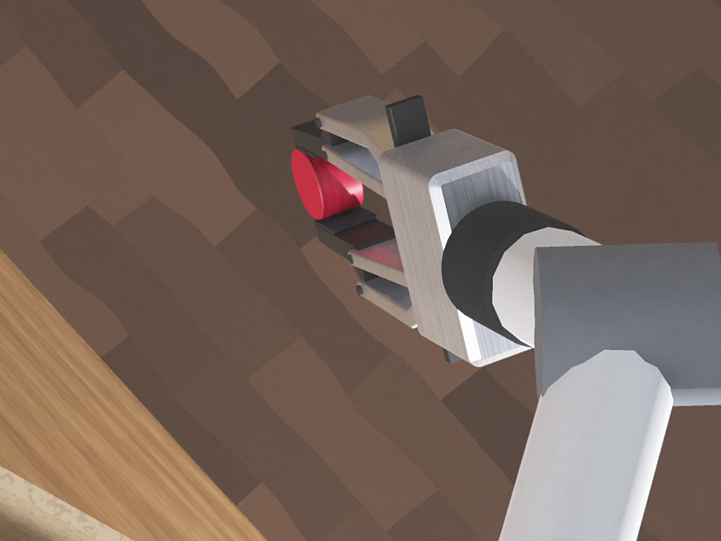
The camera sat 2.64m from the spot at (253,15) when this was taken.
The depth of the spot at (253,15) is 2.64m.
